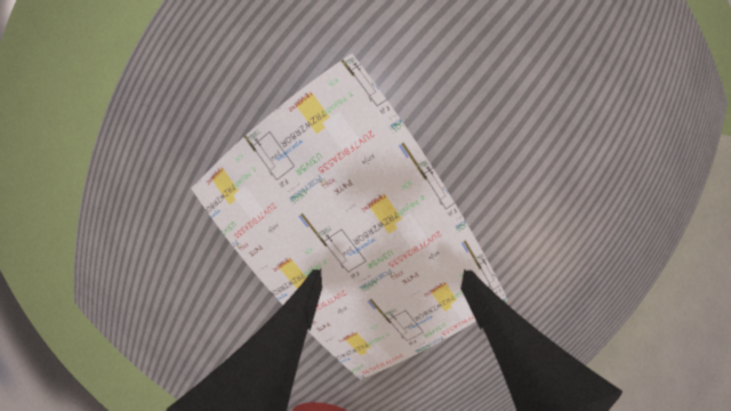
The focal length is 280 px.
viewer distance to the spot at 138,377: 1439 mm
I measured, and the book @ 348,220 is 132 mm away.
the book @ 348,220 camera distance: 132 mm
